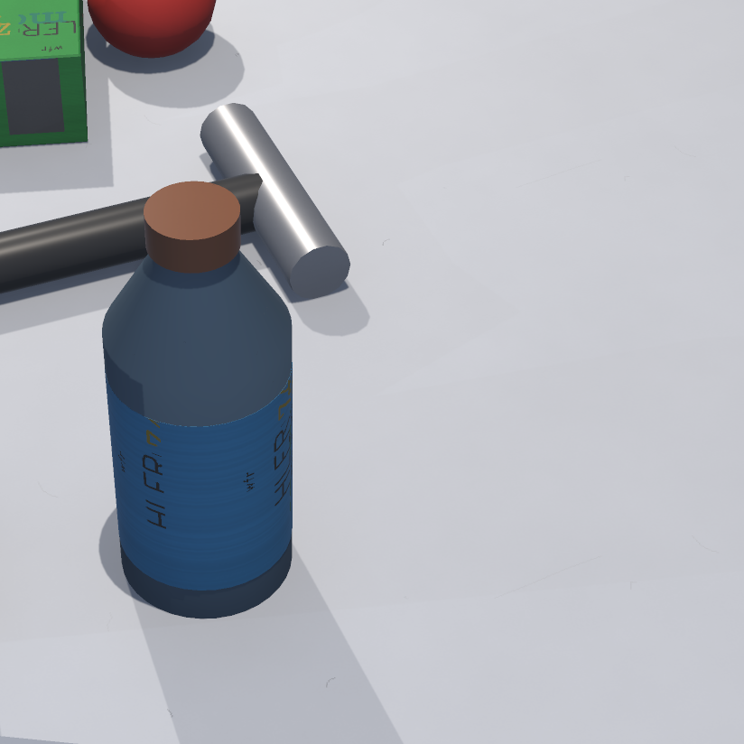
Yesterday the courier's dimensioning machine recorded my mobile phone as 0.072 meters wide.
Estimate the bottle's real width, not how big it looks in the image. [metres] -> 0.06 meters
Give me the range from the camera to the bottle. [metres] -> 0.633 meters
